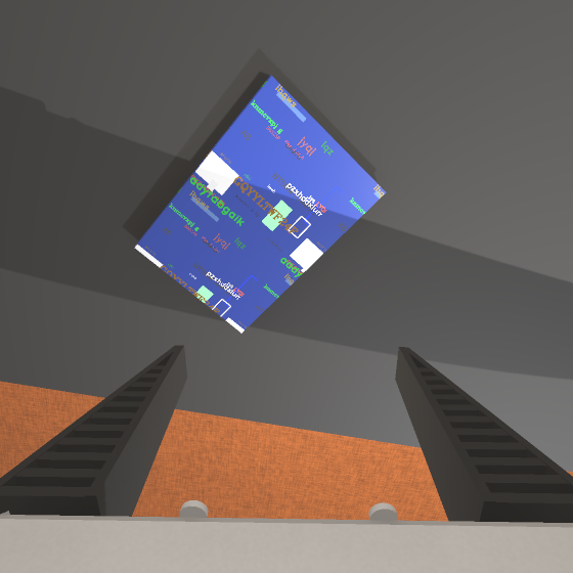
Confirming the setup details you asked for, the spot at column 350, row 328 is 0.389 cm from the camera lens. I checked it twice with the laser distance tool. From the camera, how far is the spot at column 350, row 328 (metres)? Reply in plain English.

0.389 cm can't be right. It looks like about 0.389 m.

